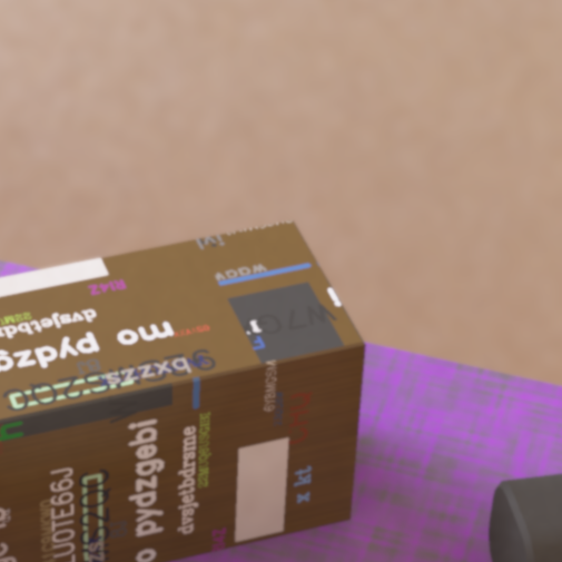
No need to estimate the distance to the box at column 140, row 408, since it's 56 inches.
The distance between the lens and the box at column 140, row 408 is 56 inches.
